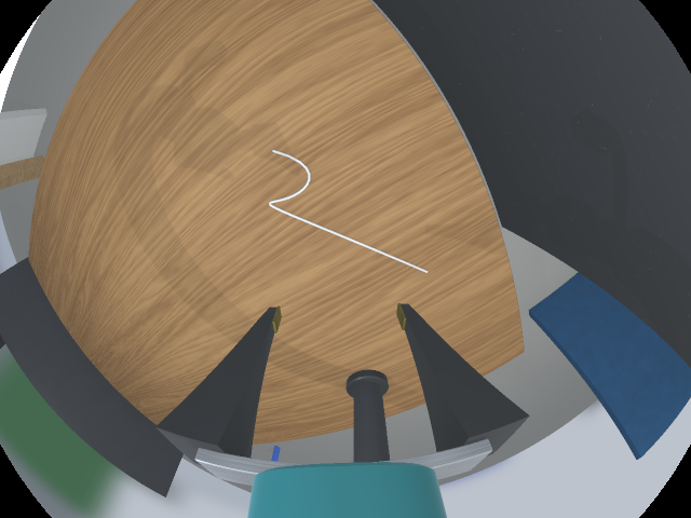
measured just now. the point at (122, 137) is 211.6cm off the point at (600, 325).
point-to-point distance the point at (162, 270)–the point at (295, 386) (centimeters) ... 43.1
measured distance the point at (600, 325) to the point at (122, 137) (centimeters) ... 211.6
